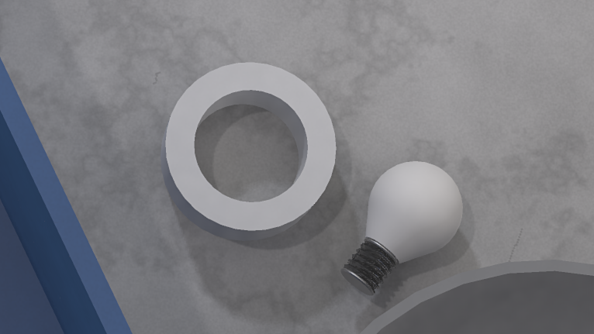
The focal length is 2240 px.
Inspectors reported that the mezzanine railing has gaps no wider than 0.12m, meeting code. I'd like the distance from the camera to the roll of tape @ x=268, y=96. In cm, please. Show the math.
Real size ≈ 5.0 cm
Edge pixels: (183, 214), (310, 88)
Size in pixels = √((310 - 183)² + (214 - 88)²) = 179 px
Distance = focal length · real size / size in pixels = 2240 · 5.0 / 179 = 62.6 cm
